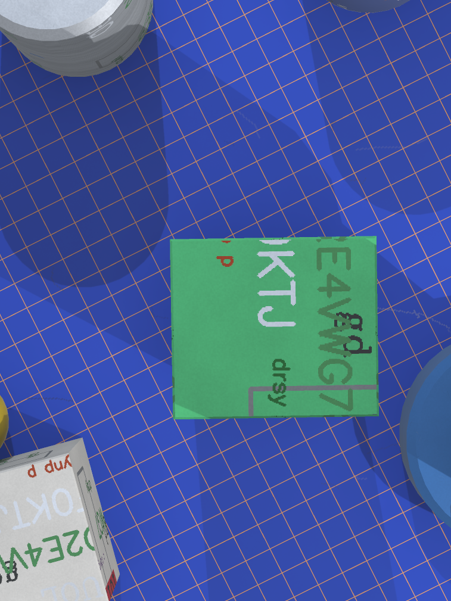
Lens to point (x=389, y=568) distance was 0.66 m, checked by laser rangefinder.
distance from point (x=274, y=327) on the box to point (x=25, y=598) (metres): 0.216
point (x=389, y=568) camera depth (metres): 0.66
